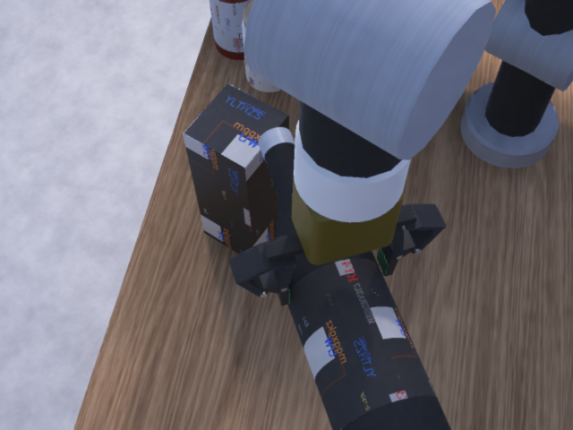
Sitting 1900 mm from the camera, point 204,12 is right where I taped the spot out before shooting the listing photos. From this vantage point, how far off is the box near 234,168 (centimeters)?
65.8

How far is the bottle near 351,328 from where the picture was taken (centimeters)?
50.3

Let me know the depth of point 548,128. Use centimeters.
84.7

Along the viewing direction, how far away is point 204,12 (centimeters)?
190

